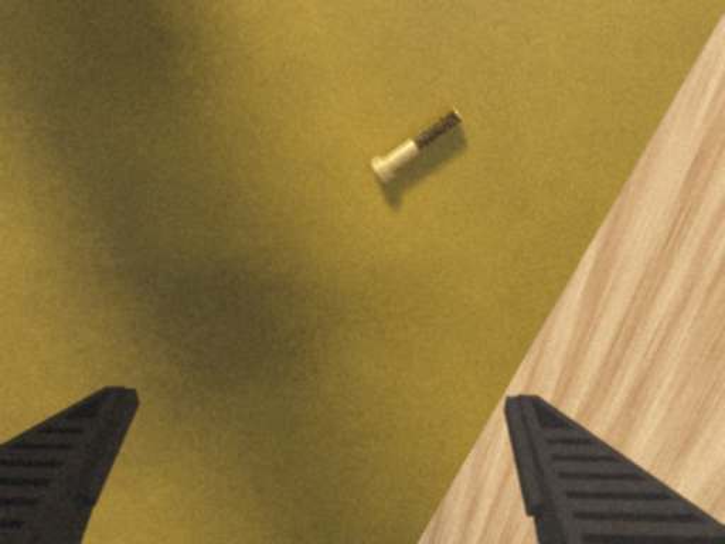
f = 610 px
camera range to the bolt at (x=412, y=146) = 0.17 m
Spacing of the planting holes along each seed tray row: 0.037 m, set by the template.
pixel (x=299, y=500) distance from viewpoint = 0.24 m
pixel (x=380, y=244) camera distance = 0.19 m
